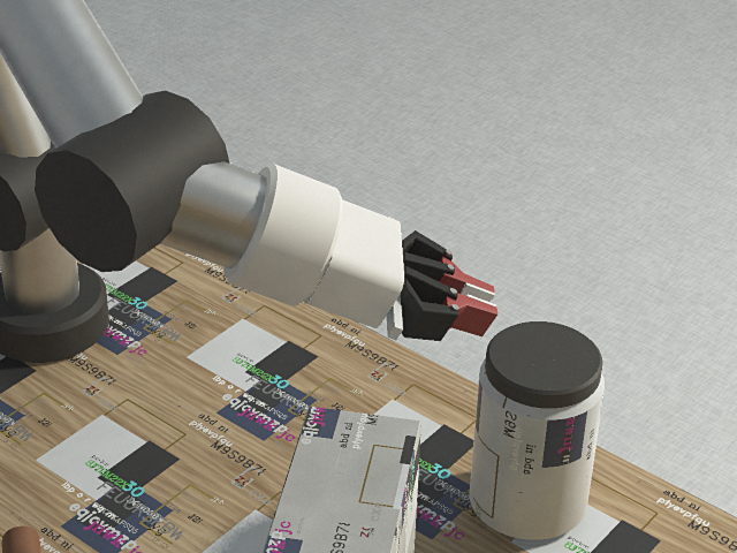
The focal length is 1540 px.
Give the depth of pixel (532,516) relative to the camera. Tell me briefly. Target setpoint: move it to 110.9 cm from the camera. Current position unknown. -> Around 103.8 cm.
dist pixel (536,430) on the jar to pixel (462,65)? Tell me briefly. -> I'd say 213.8 cm.
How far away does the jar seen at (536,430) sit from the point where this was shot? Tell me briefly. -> It's roughly 99.3 cm from the lens.
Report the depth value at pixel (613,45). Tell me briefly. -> I'd estimate 314.7 cm.
